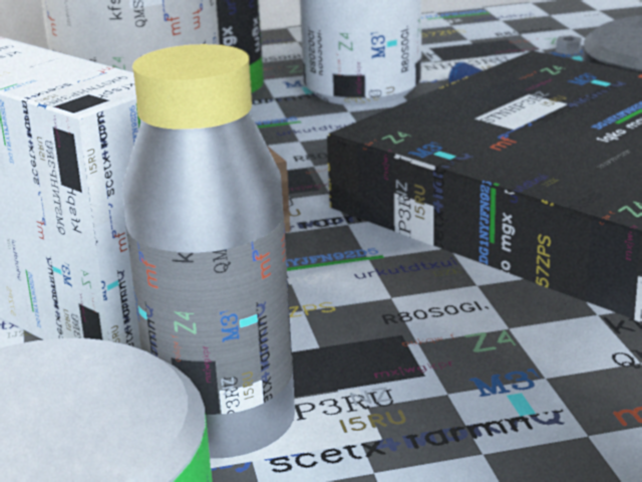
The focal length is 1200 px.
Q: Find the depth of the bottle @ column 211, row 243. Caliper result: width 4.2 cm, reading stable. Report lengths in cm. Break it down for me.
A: True size ≈ 4.2 cm (as stated)
Opposite edges: (130, 259), (284, 243)
Size in the image = √((284 - 130)² + (259 - 243)²) = 155 px
Depth = focal length · true size / size in the image = 1200 · 4.2 / 155 = 32.5 cm
